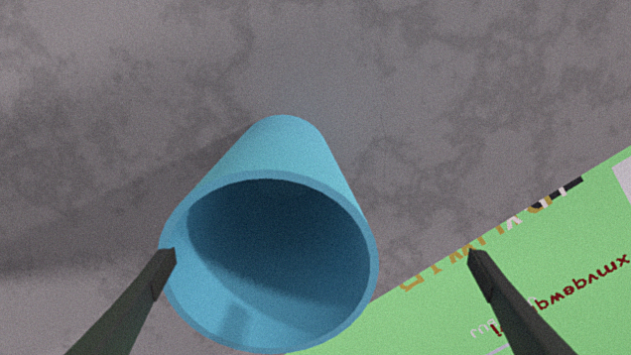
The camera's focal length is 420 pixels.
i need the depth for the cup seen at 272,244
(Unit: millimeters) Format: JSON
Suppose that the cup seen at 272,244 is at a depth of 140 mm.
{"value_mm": 140}
